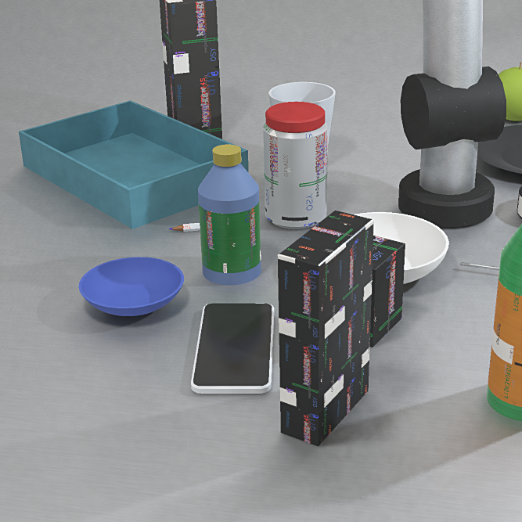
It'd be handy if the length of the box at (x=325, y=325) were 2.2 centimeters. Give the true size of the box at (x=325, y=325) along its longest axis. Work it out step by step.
Depth ≈ 84.2 cm
Edge pixels: (319, 445), (326, 217)
Size in pixels = √((326 − 319)² + (445 − 217)²) = 228 px
Focal length ≈ 1010 px
Actual size = depth × size in pixels ÷ focal length = 84.2 × 228 ÷ 1010 = 19.0 cm
